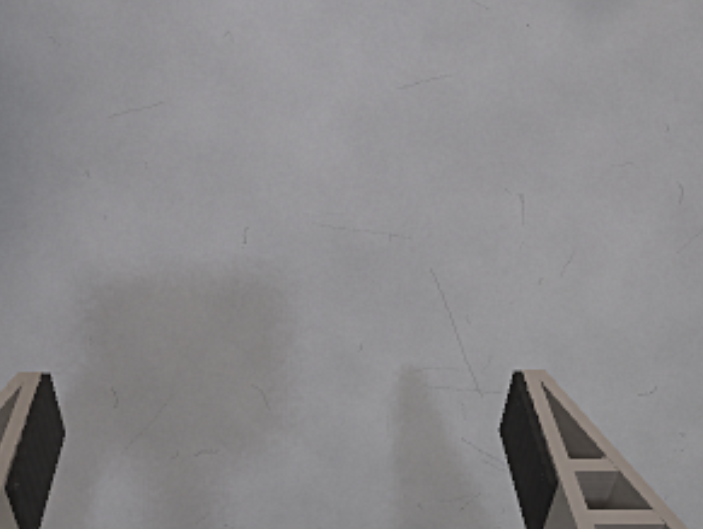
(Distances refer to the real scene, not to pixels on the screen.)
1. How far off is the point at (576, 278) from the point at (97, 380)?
About 5.7 inches.
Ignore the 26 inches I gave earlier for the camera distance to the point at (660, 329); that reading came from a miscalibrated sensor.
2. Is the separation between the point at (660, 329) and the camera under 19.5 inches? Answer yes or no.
Yes.
